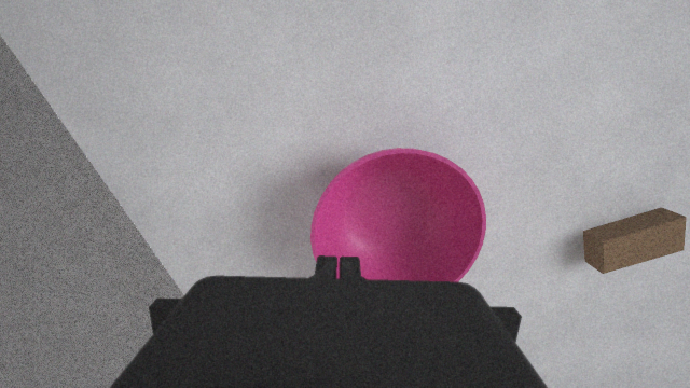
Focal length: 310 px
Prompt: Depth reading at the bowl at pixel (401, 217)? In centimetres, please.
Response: 27.8

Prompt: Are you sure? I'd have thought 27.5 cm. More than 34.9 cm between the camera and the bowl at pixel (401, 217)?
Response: no

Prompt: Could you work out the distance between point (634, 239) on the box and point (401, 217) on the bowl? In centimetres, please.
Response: 20.5

